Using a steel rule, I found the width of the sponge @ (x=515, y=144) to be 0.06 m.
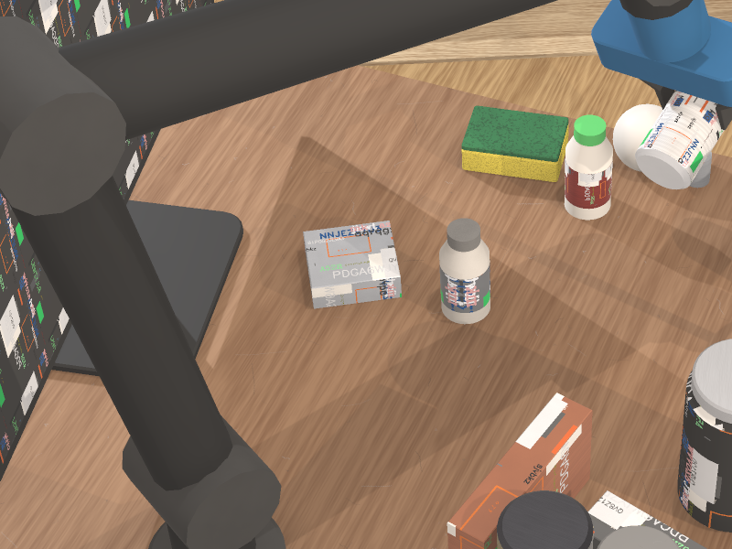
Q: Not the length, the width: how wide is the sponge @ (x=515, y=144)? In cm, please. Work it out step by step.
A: Real size = 6.0 cm (as stated)
No estimate is needed, so the answer is 6.0 cm.
